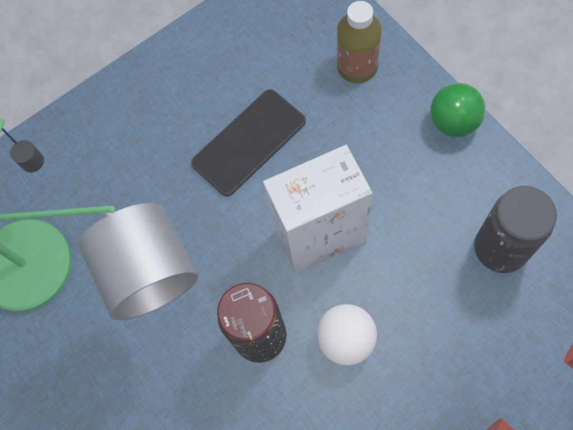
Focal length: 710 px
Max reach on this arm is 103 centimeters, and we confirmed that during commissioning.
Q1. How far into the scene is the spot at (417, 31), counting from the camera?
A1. About 181 centimeters

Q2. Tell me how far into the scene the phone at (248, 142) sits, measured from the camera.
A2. About 91 centimeters

